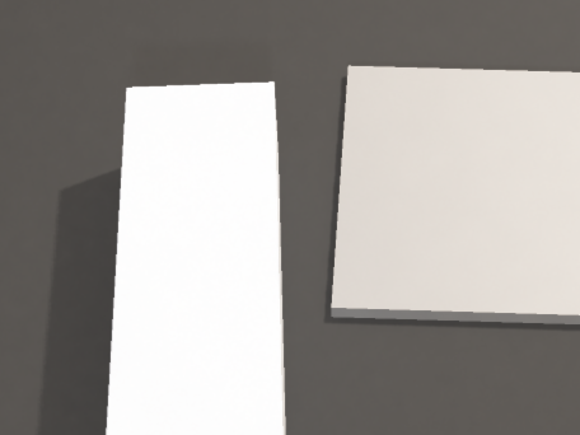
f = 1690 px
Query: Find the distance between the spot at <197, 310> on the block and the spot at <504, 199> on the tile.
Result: around 115 millimeters
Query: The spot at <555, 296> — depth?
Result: around 497 millimeters
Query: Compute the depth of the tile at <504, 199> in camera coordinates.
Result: around 523 millimeters
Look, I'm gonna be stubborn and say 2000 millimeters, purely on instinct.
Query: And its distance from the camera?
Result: around 523 millimeters
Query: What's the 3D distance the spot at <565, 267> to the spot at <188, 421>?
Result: around 133 millimeters
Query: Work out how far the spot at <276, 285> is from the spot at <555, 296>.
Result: around 88 millimeters
